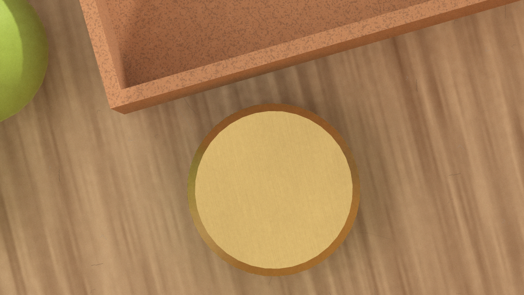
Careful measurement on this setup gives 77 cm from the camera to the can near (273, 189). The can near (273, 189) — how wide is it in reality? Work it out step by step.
Depth ≈ 77.0 cm (from the question)
Endpoints: (191, 217), (355, 162)
Span in the image = sqrt((355 - 191)^2 + (217 - 162)^2) = 173 px
Focal length ≈ 1580 px
Physical span = depth * span in the image / focal length = 77.0 * 173 / 1580 = 8.4 cm
